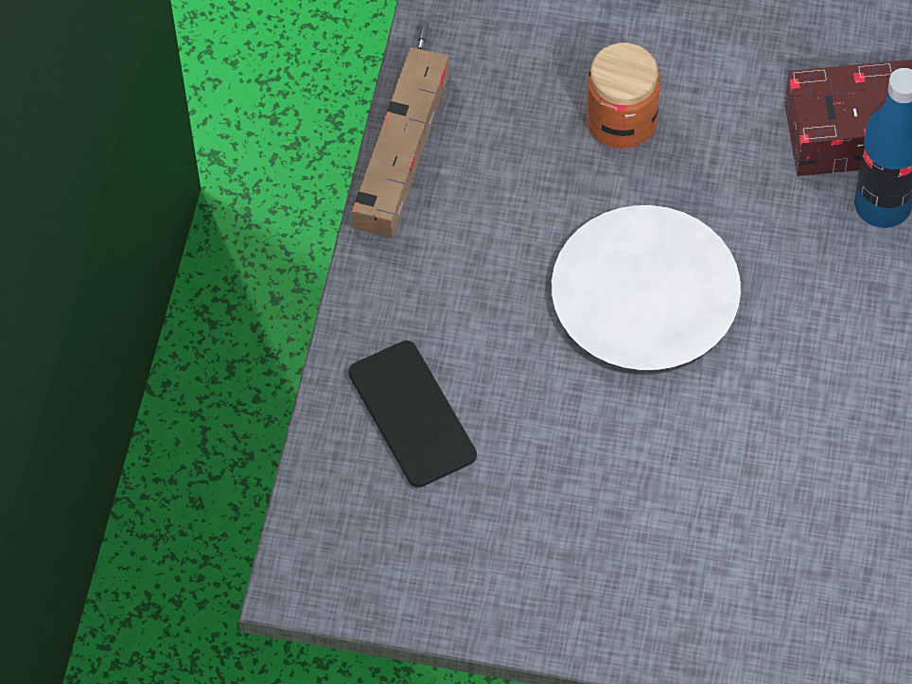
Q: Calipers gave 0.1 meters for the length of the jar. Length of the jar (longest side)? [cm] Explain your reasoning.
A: Actual size = 10.0 cm, as given
There's nothing to calculate: the length is 10.0 cm.
